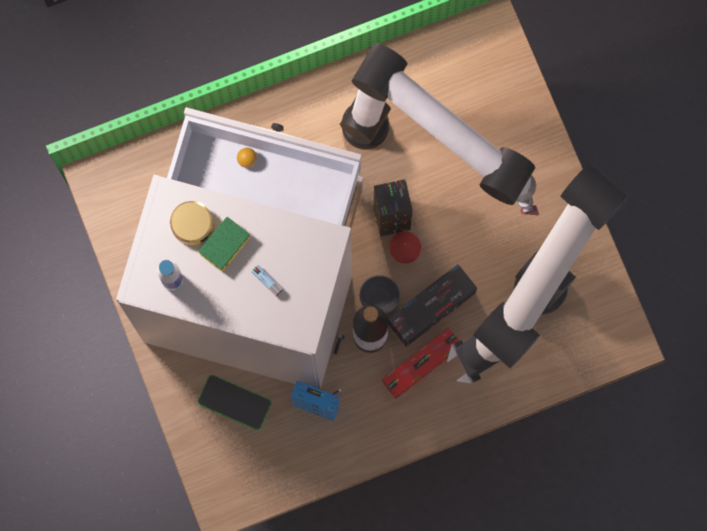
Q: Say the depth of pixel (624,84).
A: 19.3 feet.
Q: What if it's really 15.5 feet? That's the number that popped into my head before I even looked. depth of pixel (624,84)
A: 19.3 feet.
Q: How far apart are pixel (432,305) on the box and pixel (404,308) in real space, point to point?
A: 0.2 feet.
